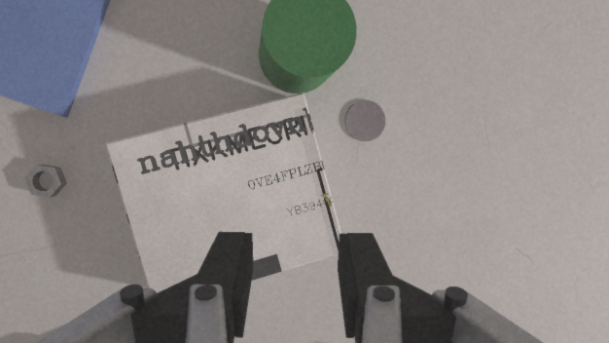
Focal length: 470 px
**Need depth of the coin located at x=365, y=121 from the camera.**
22.2 cm

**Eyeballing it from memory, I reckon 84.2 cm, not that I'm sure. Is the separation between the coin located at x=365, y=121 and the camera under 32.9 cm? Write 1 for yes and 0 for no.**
1

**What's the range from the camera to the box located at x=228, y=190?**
19 cm

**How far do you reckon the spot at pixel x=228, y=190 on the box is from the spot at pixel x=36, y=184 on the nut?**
8.5 cm

